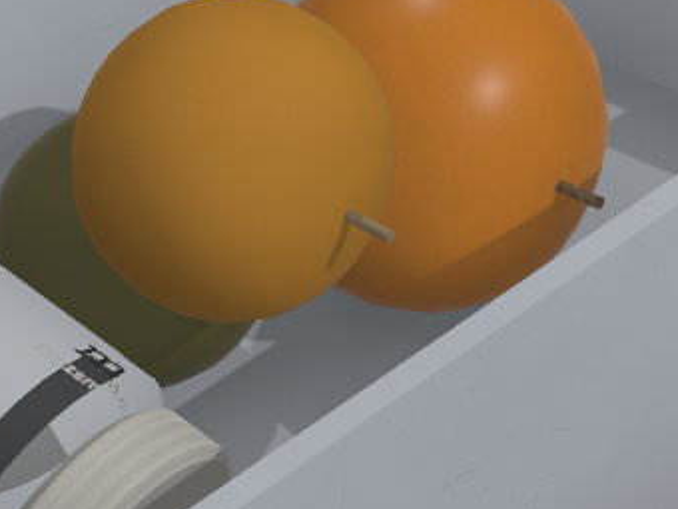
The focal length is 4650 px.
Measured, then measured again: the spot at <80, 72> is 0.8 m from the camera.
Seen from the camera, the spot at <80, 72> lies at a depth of 0.8 m.
